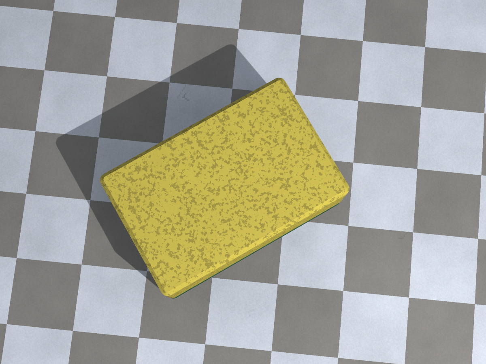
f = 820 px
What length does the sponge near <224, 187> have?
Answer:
0.103 m
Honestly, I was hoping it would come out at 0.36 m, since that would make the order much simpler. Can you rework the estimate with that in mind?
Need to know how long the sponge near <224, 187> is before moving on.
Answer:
0.103 m
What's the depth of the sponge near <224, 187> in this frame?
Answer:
0.397 m
